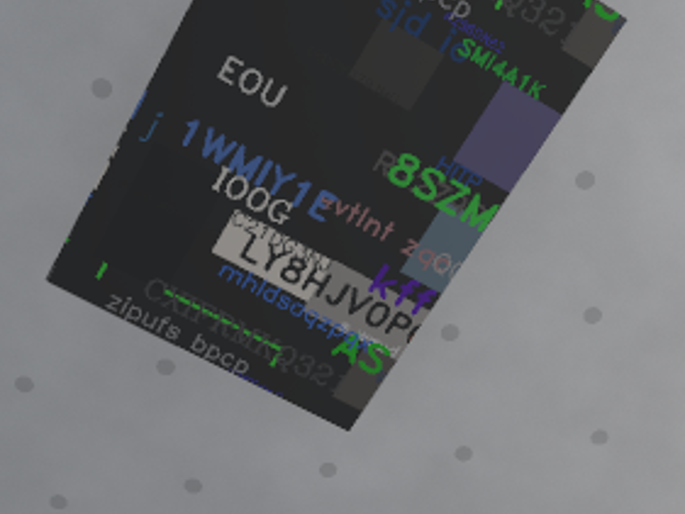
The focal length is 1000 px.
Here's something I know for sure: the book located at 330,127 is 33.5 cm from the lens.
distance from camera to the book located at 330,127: 33.5 cm.
